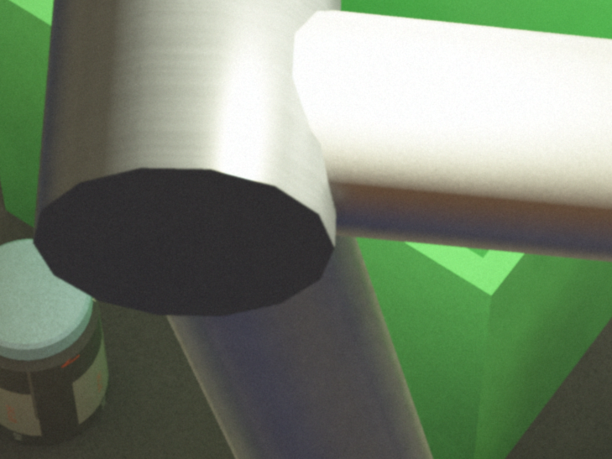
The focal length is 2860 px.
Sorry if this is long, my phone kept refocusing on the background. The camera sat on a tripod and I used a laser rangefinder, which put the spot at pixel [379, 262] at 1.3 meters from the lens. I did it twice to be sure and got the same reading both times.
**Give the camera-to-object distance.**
1.3 meters.

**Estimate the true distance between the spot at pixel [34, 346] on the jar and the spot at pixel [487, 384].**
0.22 meters.

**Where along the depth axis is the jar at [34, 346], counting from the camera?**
1.37 meters.

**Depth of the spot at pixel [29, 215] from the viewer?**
1.52 meters.

